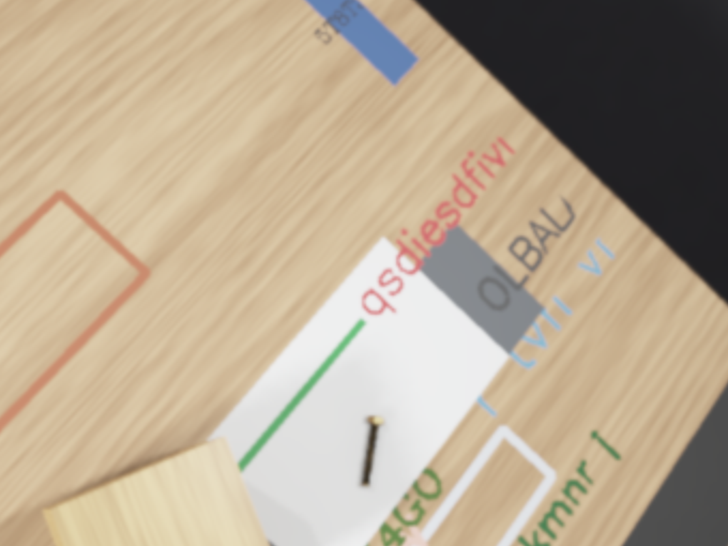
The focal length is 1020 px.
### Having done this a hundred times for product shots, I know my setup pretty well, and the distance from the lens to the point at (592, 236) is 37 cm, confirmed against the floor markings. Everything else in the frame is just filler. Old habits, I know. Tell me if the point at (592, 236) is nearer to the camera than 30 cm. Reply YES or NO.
NO.

